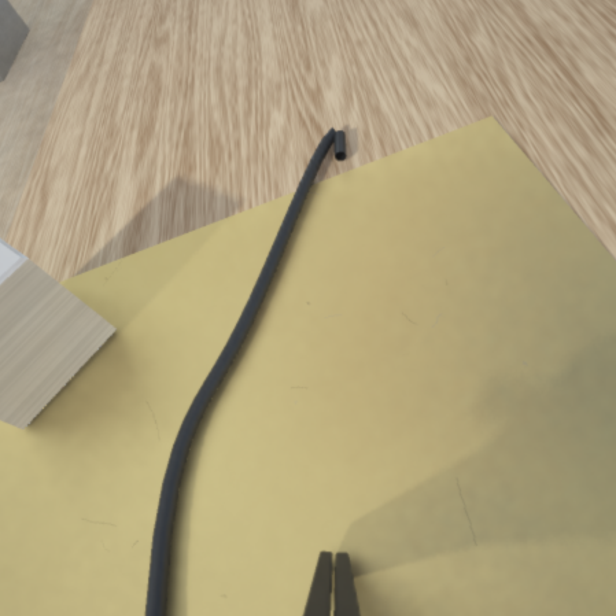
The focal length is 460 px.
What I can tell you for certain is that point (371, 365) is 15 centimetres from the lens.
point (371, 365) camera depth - 15 centimetres
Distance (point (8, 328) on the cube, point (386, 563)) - 14 centimetres
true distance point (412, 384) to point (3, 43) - 240 centimetres
